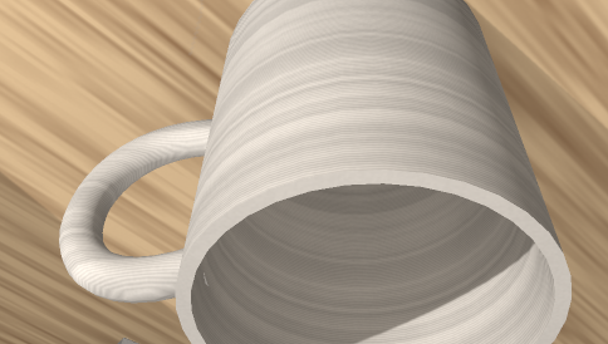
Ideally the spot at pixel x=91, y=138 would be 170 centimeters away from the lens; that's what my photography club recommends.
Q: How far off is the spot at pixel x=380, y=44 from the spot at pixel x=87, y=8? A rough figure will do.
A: Straight-line distance, the spot at pixel x=87, y=8 to the spot at pixel x=380, y=44: 9 centimeters.
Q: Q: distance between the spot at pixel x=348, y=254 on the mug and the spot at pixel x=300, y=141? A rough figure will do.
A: Measured in 3D, the distance from the spot at pixel x=348, y=254 on the mug to the spot at pixel x=300, y=141 is 8 centimeters.
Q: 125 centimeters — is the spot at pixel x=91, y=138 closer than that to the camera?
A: yes
